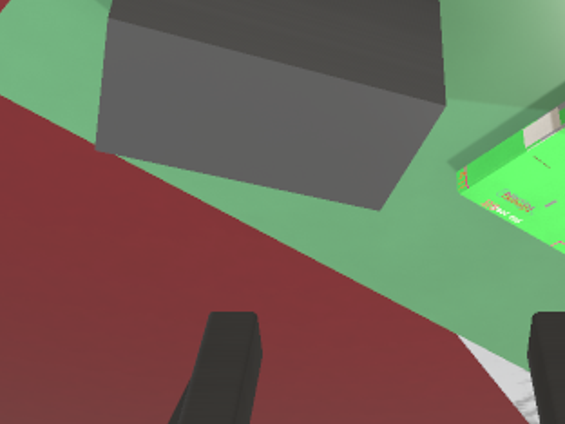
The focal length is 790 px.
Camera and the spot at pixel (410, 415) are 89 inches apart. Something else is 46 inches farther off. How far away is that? 135 inches
